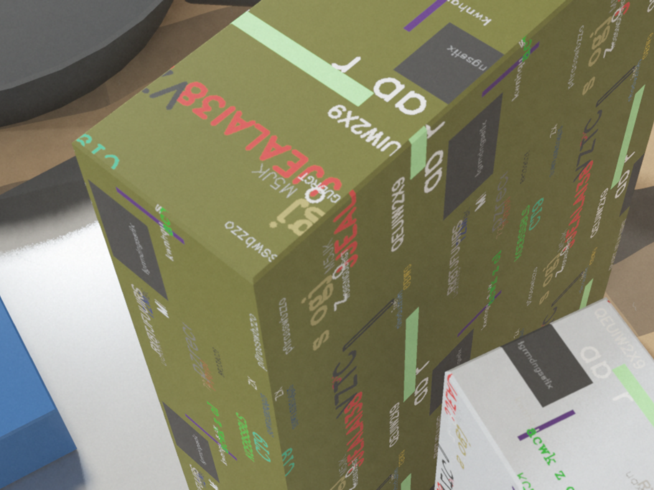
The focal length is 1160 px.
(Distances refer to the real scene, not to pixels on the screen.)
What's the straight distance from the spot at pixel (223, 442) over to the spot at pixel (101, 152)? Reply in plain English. The 3D distance between the spot at pixel (223, 442) and the spot at pixel (101, 152) comes to 10.5 cm.
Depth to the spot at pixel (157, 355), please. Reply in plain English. Seen from the camera, the spot at pixel (157, 355) lies at a depth of 30.2 cm.
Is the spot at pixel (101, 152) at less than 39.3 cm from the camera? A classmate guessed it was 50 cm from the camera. yes
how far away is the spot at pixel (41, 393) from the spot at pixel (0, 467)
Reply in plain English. Measured in 3D, the distance from the spot at pixel (0, 467) to the spot at pixel (41, 393) is 3 cm.
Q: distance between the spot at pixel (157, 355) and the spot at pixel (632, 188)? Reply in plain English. The distance from the spot at pixel (157, 355) to the spot at pixel (632, 188) is 17.8 cm.
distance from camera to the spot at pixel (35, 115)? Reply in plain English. The camera depth at the spot at pixel (35, 115) is 51.7 cm.
